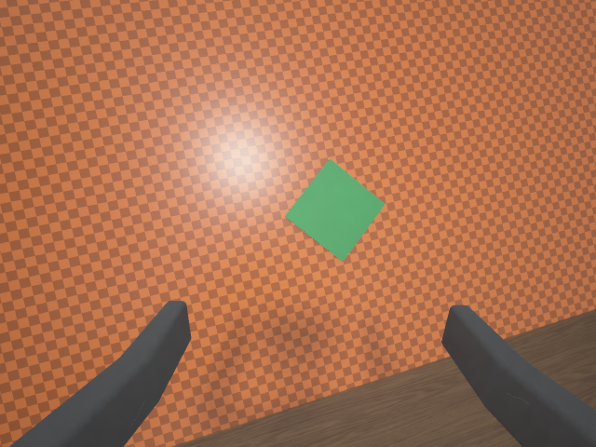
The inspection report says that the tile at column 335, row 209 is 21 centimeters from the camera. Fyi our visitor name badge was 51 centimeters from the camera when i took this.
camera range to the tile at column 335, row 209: 21 centimeters.
